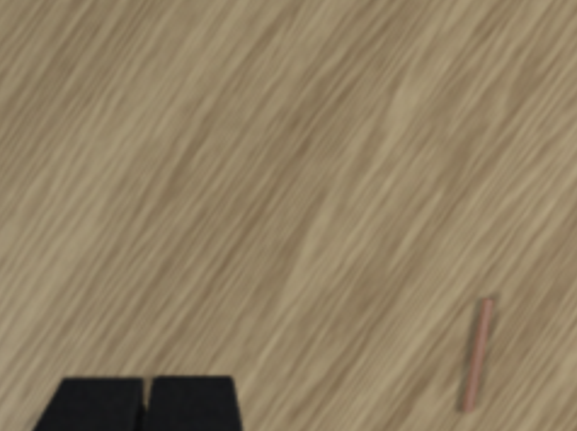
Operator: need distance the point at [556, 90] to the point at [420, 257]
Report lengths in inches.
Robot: 3.4
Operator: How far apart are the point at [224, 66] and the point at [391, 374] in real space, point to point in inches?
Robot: 5.7
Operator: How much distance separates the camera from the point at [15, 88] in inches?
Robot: 12.7
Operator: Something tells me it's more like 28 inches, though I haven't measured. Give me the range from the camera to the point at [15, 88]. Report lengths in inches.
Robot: 12.7
